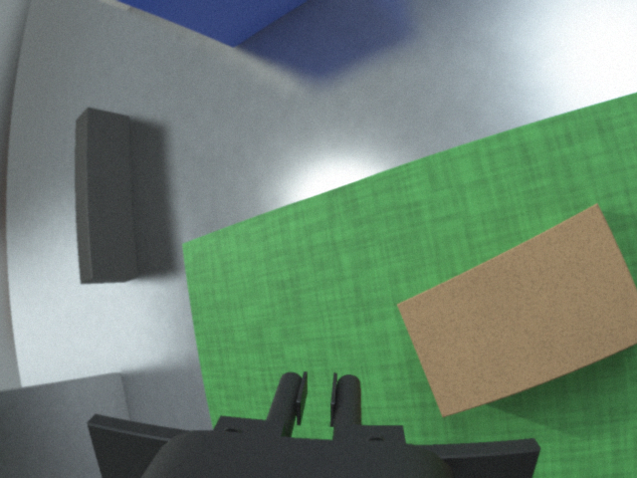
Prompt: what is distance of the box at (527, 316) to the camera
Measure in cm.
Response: 24 cm

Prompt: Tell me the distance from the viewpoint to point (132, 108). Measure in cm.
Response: 197.7 cm

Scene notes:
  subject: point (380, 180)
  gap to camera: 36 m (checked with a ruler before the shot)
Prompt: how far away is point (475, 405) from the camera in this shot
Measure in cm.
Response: 25.6 cm

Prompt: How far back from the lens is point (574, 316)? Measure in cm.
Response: 22.2 cm

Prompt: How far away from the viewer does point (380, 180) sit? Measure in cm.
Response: I think there's been a mix-up: it looks like 35.9 cm, not 36 m.

